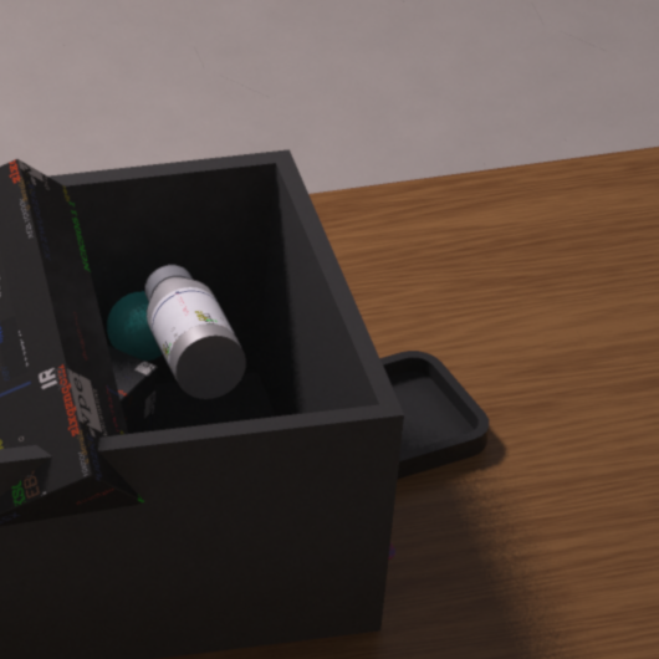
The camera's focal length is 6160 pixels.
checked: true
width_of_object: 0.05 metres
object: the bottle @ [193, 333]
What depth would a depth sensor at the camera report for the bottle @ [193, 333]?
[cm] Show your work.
Physical size ≈ 5.0 cm (as stated)
Edge pixels: (161, 347), (222, 315)
Size in the image = sqrt((222 - 161)^2 + (347 - 315)^2) = 69 px
Depth = focal length * physical size / size in the image = 6160 * 5.0 / 69 = 446.4 cm
